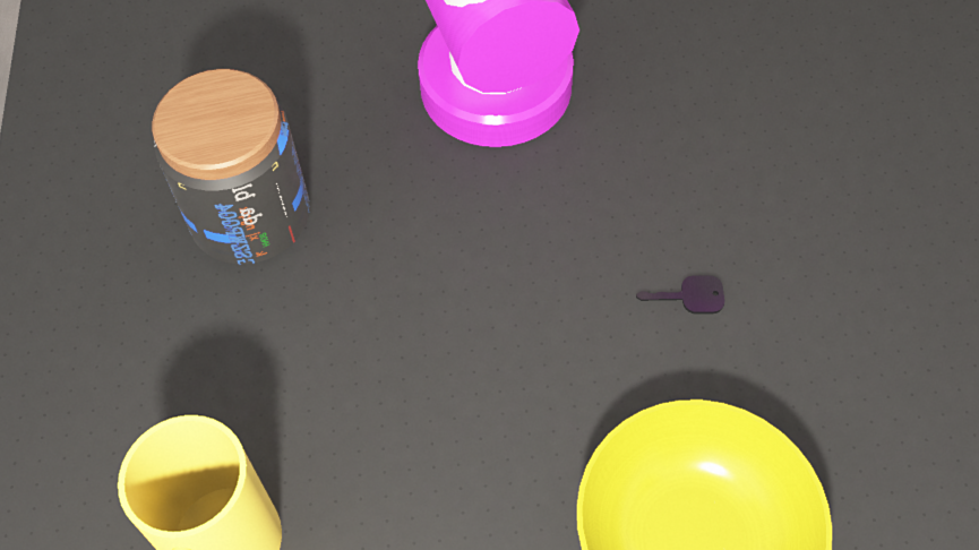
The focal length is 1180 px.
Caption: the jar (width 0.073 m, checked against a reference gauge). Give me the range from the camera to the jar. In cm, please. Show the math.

True span = 7.3 cm (as stated)
Opposite edges: (172, 193), (292, 139)
Span in the image = √((292 - 172)² + (193 - 139)²) = 132 px
Distance = focal length · true span / span in the image = 1180 · 7.3 / 132 = 65.3 cm
